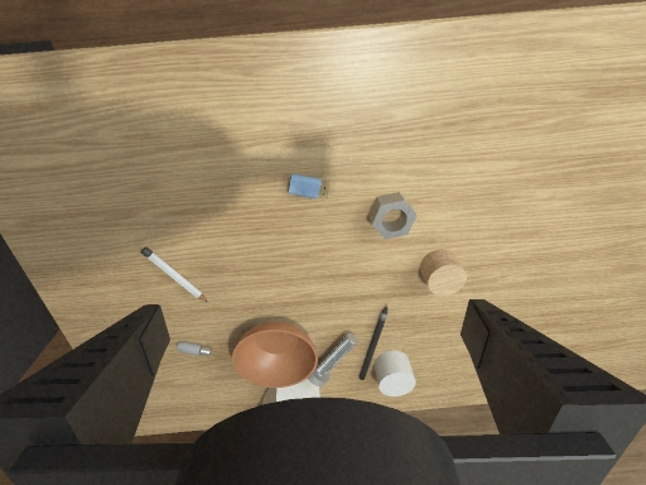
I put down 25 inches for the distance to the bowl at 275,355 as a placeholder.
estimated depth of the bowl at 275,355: 18.1 inches
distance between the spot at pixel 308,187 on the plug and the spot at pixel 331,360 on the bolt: 9 inches
